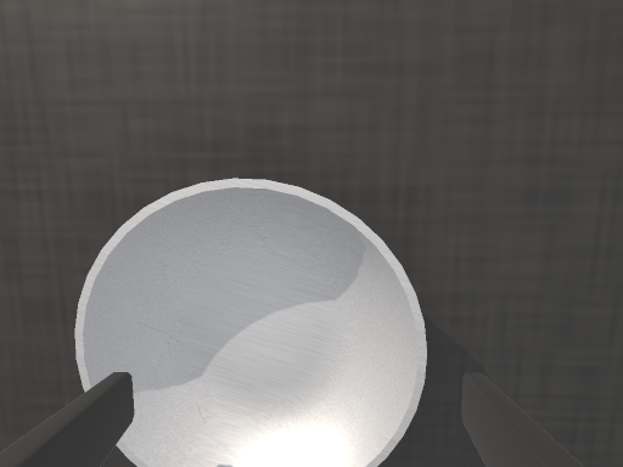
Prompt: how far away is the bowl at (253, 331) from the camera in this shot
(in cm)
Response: 17.9 cm

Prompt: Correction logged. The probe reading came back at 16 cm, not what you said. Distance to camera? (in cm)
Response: 16 cm

